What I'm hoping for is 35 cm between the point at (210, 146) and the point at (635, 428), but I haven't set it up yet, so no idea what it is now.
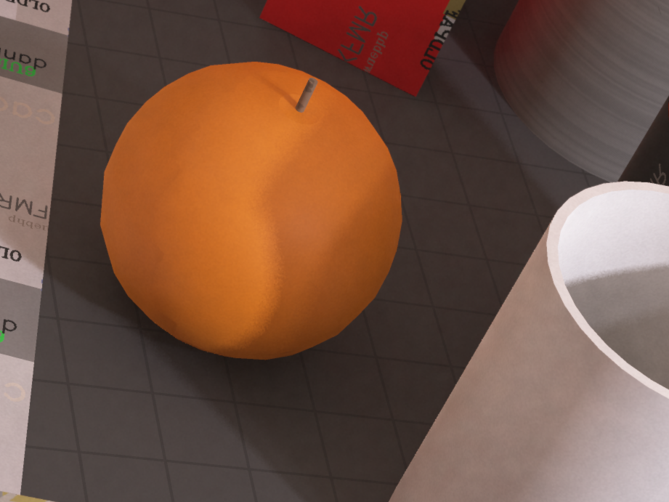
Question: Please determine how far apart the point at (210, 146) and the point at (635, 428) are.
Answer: Straight line: 13.8 cm.

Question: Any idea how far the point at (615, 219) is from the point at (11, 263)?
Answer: roughly 16.9 cm

